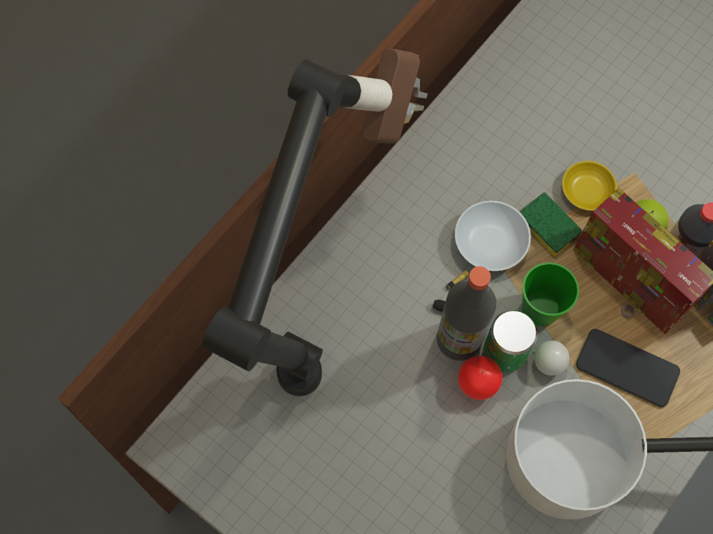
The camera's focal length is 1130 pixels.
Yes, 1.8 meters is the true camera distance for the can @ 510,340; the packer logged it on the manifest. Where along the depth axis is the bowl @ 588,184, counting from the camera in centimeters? 202
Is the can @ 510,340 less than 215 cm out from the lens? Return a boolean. True
